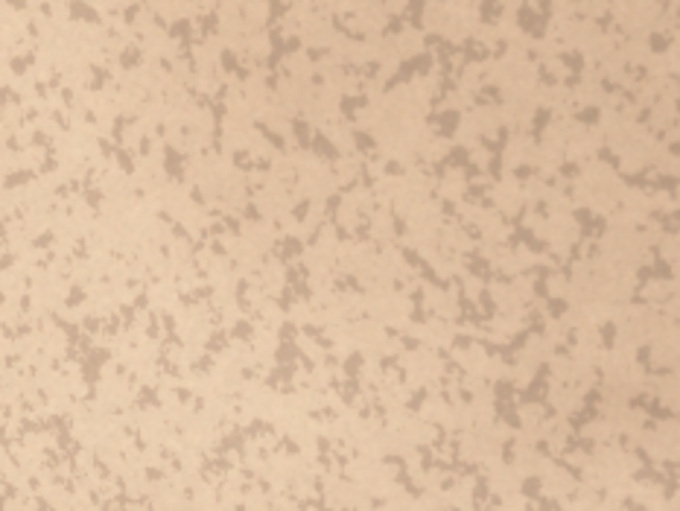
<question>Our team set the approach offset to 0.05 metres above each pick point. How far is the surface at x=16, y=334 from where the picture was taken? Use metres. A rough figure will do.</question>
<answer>0.17 metres.</answer>
